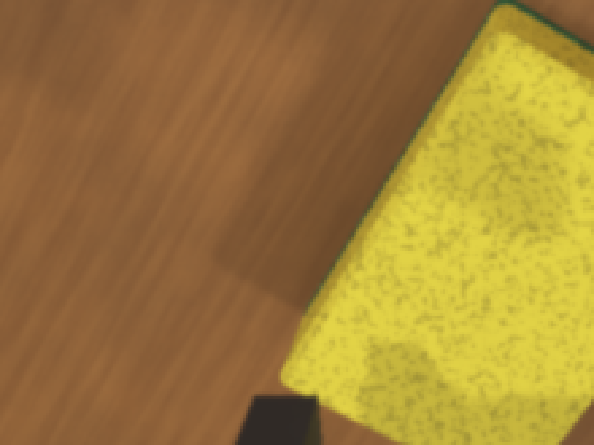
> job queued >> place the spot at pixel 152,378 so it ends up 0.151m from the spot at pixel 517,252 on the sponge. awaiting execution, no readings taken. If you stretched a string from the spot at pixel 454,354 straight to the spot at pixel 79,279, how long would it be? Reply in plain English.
~0.102m
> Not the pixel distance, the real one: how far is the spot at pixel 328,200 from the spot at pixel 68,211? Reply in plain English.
Estimated: 0.064m.
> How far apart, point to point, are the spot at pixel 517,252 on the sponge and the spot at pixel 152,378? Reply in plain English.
Straight line: 0.115m.
